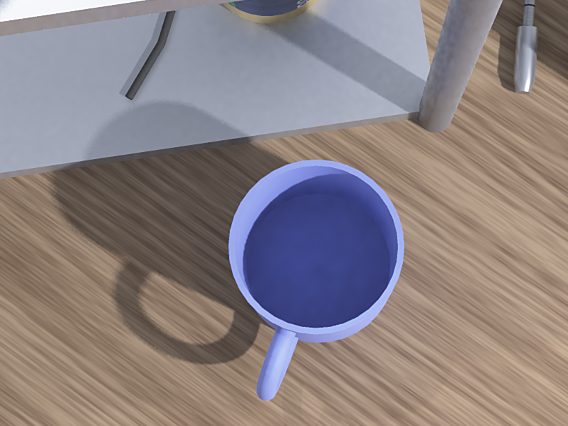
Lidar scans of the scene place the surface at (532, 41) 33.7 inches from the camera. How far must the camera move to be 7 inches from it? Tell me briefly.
Going by the figure you gave, it's 26.7 inches.
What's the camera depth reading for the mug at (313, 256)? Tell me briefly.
The camera sees the mug at (313, 256) at a depth of 33.5 inches.
